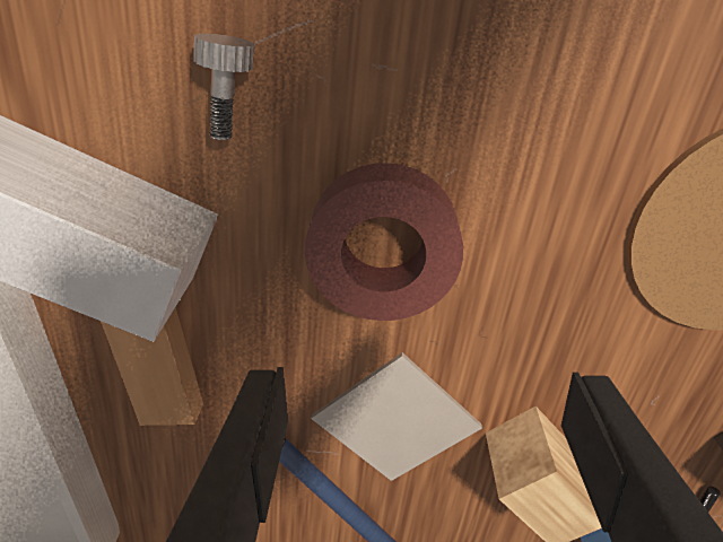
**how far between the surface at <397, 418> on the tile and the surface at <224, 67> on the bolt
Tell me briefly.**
Estimated: 0.177 meters.

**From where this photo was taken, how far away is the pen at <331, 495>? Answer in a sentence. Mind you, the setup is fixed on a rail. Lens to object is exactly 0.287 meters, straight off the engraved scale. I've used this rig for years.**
The camera is 0.287 meters from the pen at <331, 495>.

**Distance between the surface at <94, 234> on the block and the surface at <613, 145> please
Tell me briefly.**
Straight line: 0.182 meters.

